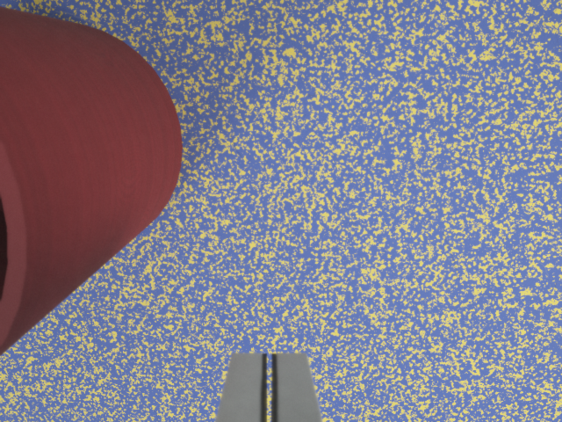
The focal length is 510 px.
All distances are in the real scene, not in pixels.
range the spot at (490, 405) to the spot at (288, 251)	9 cm
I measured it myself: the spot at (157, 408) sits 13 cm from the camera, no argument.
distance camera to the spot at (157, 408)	13 cm
